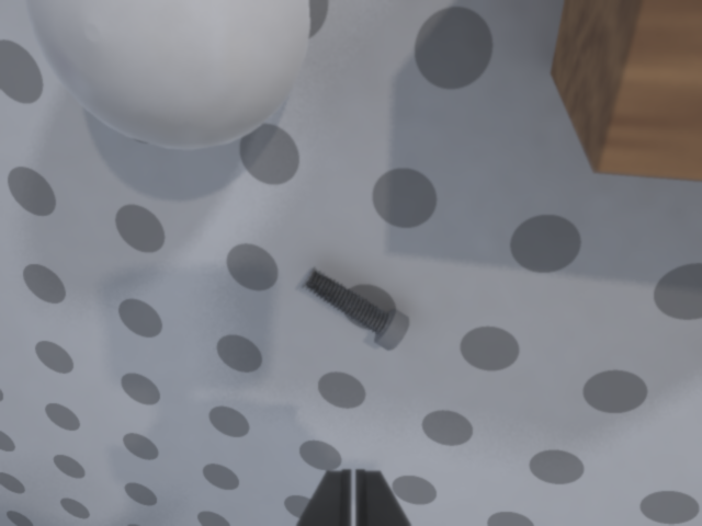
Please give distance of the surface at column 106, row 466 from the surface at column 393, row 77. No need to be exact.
Around 29 centimeters
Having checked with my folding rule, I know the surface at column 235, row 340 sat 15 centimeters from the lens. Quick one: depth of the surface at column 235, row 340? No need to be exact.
15 centimeters
